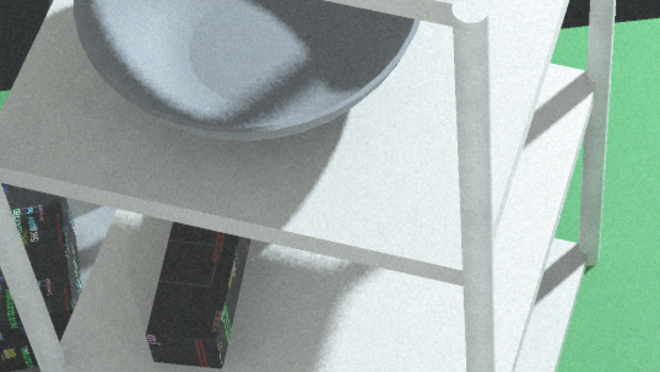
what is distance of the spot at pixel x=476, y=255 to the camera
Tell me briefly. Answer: Maybe 103.8 centimeters.
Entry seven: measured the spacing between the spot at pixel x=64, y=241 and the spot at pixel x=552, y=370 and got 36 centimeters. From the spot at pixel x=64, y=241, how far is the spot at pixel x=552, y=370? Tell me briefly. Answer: 36 centimeters
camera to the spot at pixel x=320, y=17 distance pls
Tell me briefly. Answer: The camera is 115.9 centimeters from the spot at pixel x=320, y=17.
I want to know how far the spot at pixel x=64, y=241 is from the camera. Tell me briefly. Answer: 154.1 centimeters.
